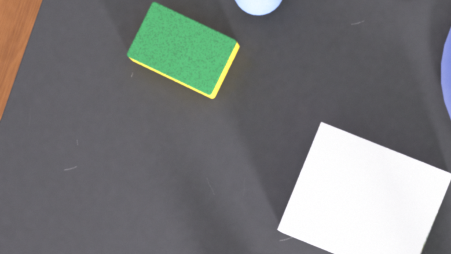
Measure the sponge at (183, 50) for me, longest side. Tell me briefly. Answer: 0.11 m, roughly.
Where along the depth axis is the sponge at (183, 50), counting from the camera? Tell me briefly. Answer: Depth: 1.7 m.
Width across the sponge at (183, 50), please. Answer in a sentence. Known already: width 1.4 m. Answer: 1.4 m can't be right. It looks like about 0.07 m.
